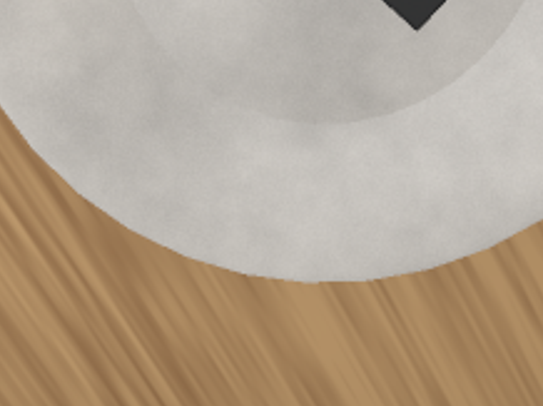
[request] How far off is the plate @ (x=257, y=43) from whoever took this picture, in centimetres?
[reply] 33.1 cm
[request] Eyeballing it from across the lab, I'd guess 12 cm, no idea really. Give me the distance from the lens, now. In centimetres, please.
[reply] 33.1 cm
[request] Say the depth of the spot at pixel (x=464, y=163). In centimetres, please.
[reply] 33.7 cm
